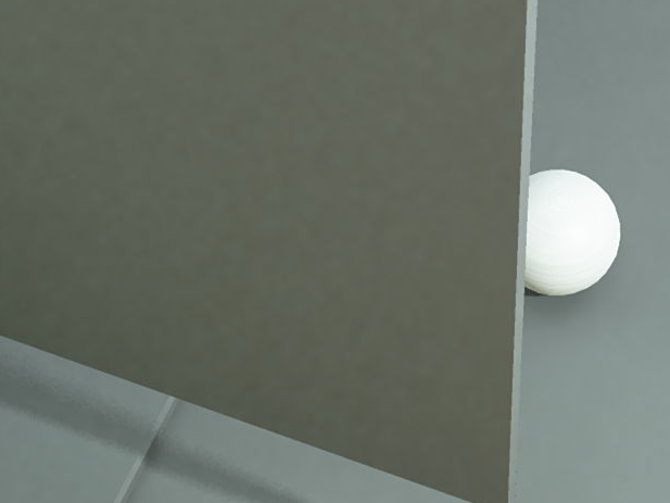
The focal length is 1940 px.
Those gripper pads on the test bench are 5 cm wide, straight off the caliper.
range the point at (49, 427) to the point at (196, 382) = 14 cm
